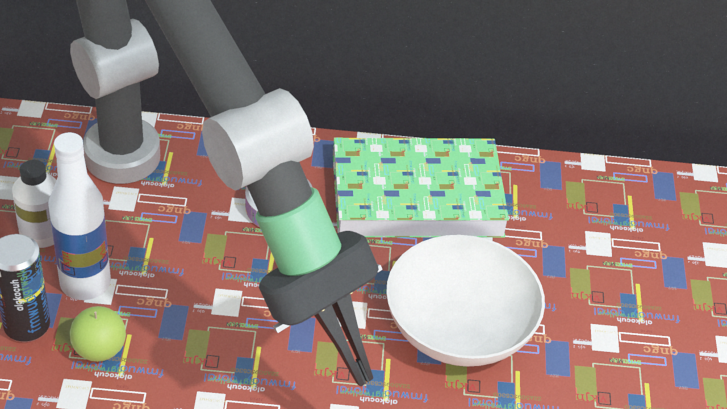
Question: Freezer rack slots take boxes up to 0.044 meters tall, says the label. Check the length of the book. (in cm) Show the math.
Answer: Distance ≈ 175.5 cm
Edges: (335, 187), (502, 187)
Apparent size = 502 - 335 = 167 px
Focal length ≈ 1390 px
Physical size = distance × apparent size / focal length = 175.5 × 167 / 1390 = 21.1 cm
